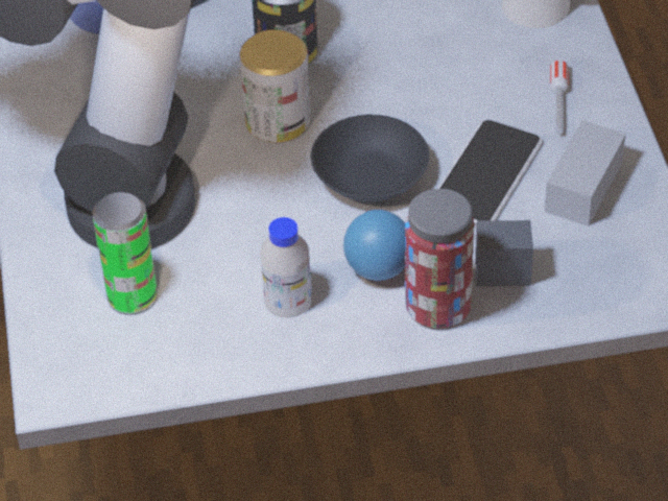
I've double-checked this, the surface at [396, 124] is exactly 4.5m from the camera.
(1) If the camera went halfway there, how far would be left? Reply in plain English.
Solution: That comes to 2.25m.
